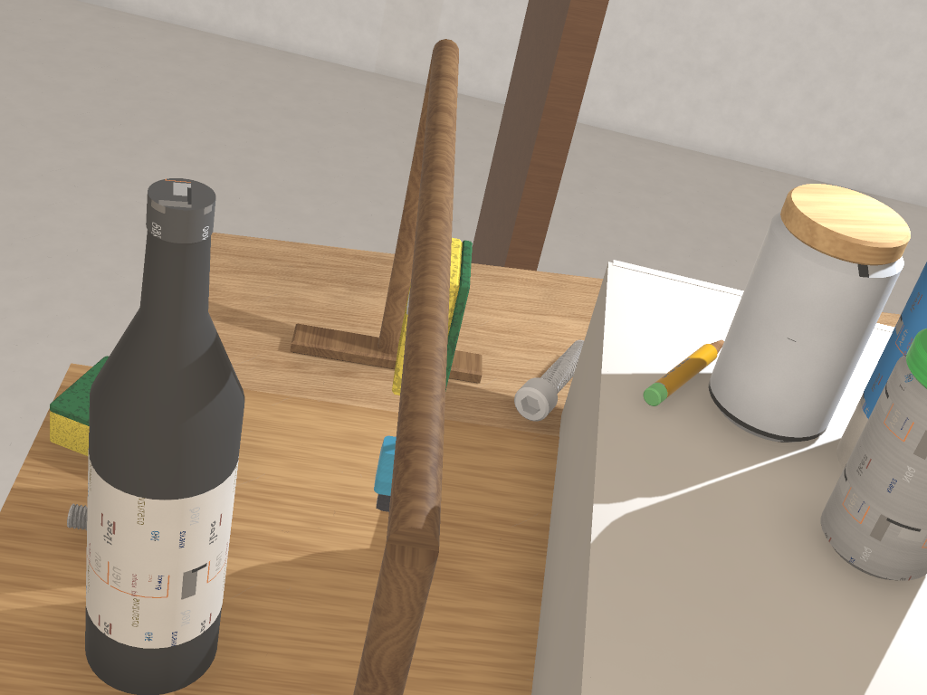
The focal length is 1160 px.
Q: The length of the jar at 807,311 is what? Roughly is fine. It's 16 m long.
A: 16 m can't be right. It looks like about 16 cm.
